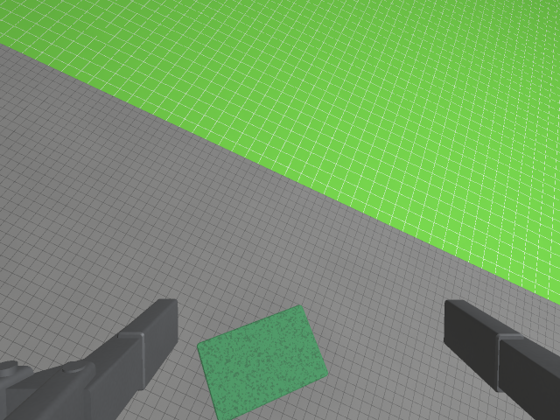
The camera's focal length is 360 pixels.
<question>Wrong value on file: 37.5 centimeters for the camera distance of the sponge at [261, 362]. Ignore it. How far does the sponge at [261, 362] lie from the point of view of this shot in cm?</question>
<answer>Around 32.2 centimeters</answer>
